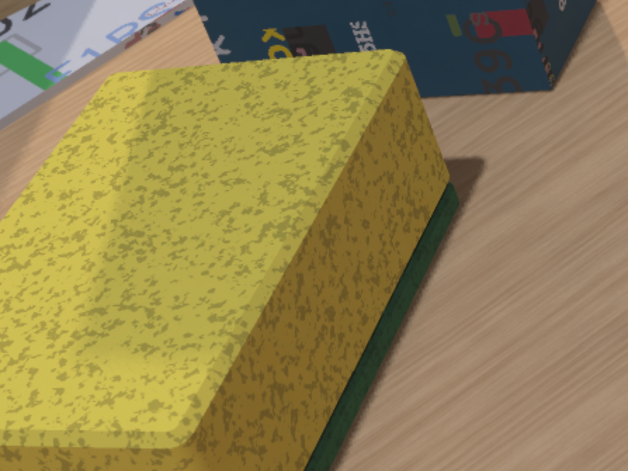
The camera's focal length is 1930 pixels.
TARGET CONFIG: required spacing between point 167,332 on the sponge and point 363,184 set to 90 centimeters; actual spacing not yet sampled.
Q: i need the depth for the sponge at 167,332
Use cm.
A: 34.2 centimeters
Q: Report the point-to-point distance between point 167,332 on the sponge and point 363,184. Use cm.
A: 5.6 centimeters
